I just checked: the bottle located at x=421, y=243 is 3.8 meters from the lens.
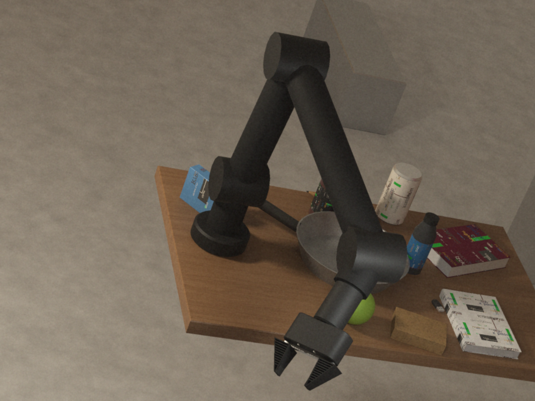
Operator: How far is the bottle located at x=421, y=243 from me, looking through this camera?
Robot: Depth: 3.8 meters.
